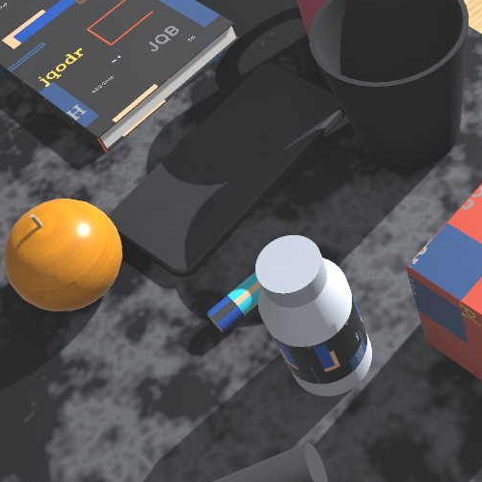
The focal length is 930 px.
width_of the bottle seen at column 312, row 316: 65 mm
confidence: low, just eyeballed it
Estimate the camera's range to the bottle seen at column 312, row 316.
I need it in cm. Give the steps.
Real size ≈ 4.1 cm
Opposite edges: (271, 335), (352, 294)
Apparent size = √((352 − 271)² + (335 − 294)²) = 91 px
Distance from the camera = focal length × real size / apparent size = 930 × 4.1 / 91 = 41.9 cm
